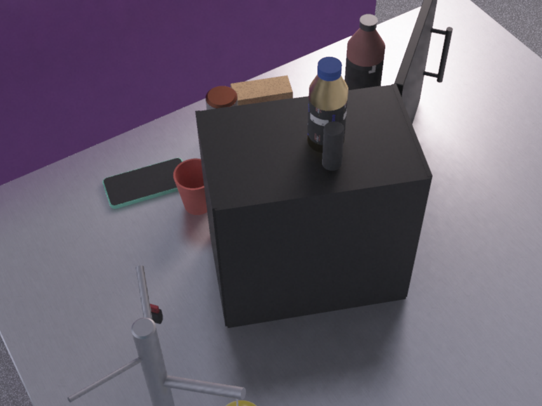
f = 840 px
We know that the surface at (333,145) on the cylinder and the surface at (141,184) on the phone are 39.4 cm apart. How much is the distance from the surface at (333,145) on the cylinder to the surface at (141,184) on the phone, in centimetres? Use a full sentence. The segment joining the surface at (333,145) on the cylinder and the surface at (141,184) on the phone has a length of 39.4 centimeters.
